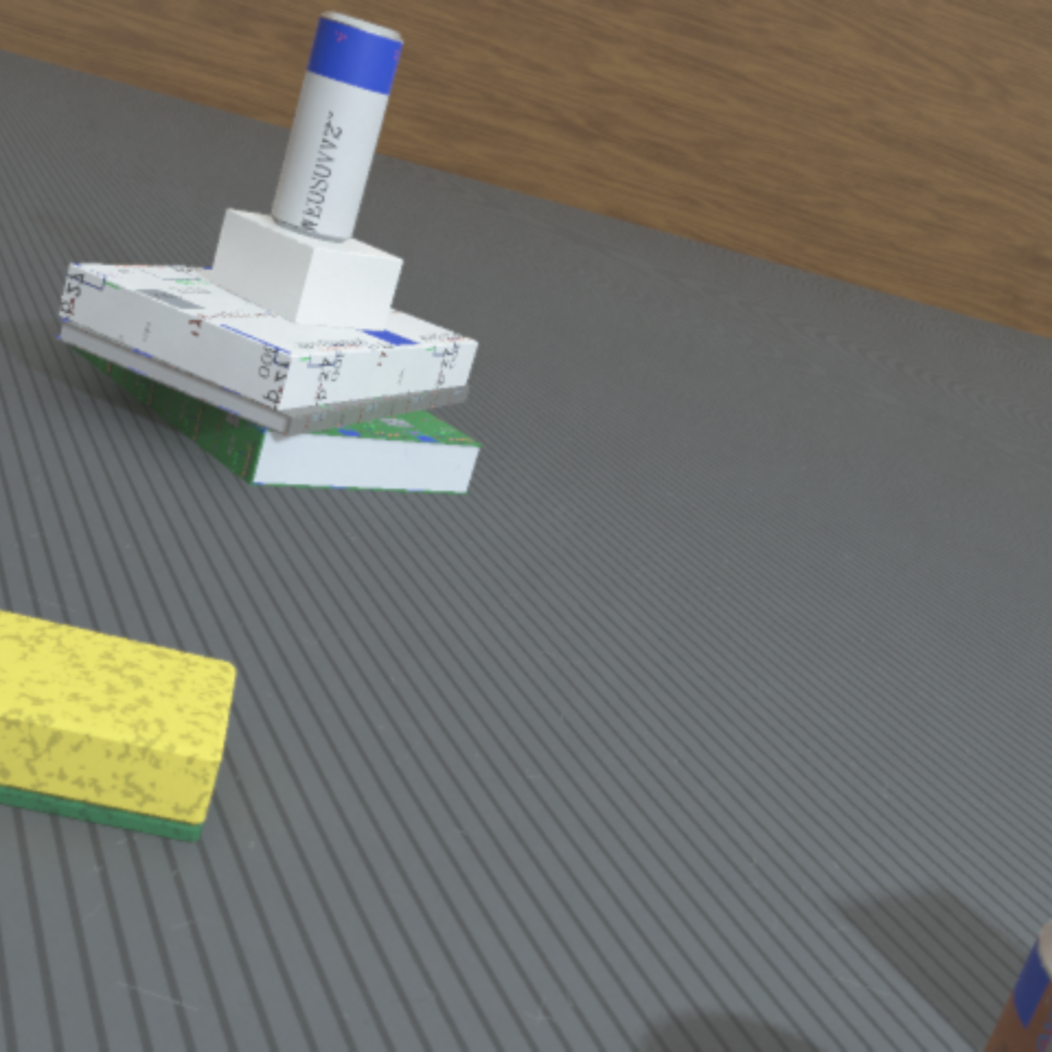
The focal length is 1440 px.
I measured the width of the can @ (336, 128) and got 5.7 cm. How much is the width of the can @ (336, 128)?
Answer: 5.7 cm
